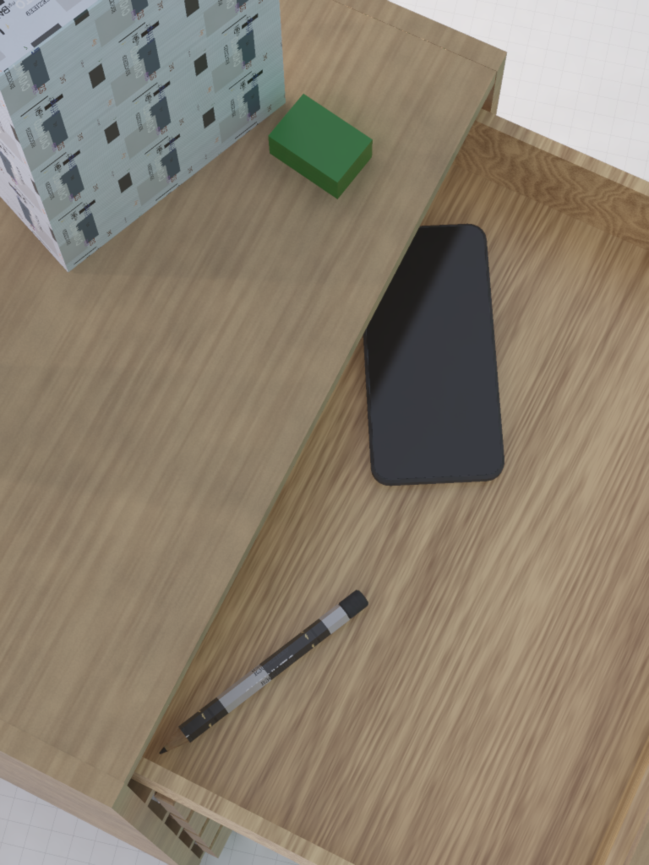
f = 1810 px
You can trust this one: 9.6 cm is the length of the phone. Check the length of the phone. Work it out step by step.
Physical size ~ 9.6 cm (your figure)
No estimate is needed, so the answer is 9.6 cm.
